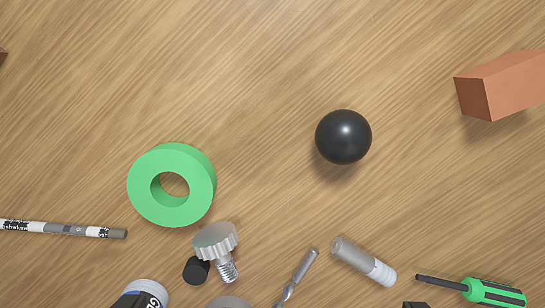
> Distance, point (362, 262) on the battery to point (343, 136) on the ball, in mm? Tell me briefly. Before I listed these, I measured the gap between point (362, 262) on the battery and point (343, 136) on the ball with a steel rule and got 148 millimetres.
No need to estimate: it's 148 millimetres.
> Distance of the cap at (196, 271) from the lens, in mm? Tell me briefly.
It's 304 millimetres away.
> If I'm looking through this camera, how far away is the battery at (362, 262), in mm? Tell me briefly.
That's 298 millimetres.
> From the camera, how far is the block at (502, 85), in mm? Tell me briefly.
The depth is 229 millimetres.
